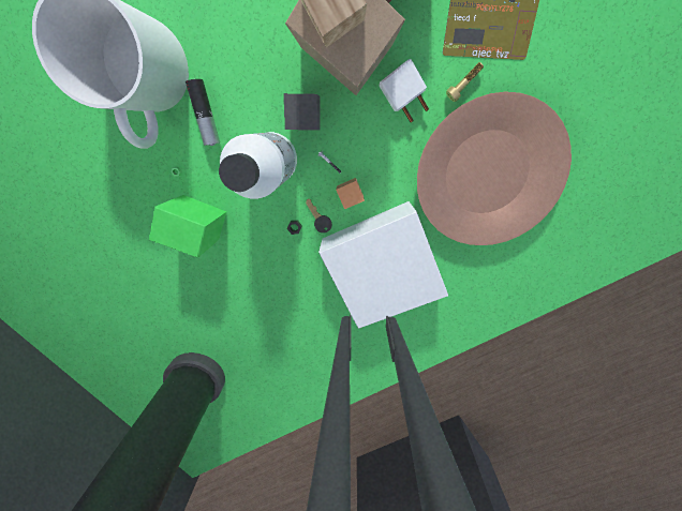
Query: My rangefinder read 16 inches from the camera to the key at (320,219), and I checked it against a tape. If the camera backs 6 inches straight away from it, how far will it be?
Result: 22 inches
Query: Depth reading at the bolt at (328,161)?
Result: 15 inches
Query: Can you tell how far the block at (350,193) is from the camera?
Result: 15 inches
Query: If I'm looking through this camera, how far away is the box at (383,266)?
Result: 15 inches
